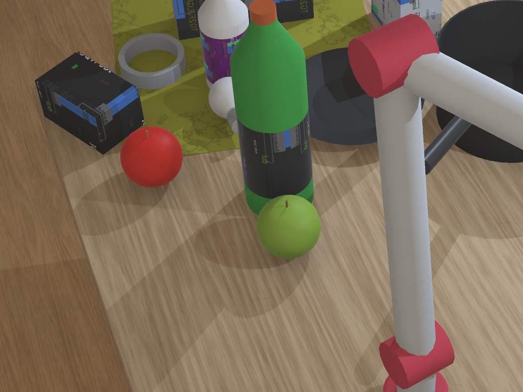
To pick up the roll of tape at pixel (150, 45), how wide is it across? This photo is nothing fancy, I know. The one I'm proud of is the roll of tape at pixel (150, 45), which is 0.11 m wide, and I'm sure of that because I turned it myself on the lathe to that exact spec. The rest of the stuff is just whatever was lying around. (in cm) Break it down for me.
Actual size = 11.0 cm (given)
Answer: 11.0 cm
